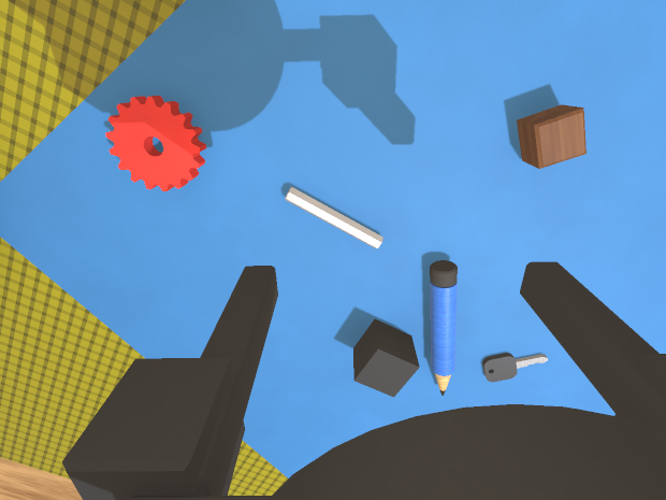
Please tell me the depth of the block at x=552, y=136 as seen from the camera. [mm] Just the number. 170
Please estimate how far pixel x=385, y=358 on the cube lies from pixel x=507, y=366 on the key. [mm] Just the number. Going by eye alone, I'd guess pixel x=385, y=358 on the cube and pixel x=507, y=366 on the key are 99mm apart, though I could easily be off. 102
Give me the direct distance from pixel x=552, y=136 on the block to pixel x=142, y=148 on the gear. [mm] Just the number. 208
